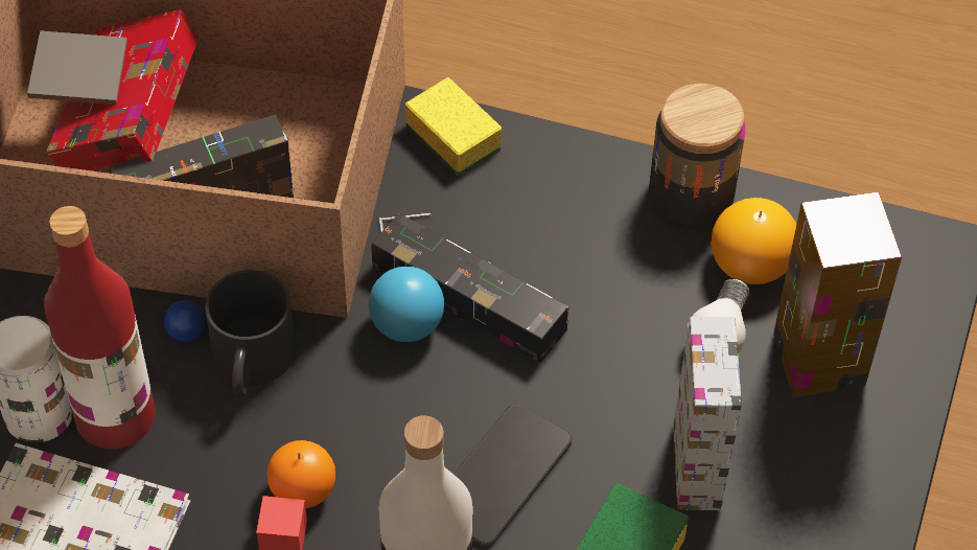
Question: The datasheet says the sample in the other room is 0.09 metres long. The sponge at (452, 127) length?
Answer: 0.1 metres

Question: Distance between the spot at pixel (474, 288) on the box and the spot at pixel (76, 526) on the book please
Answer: 0.44 metres

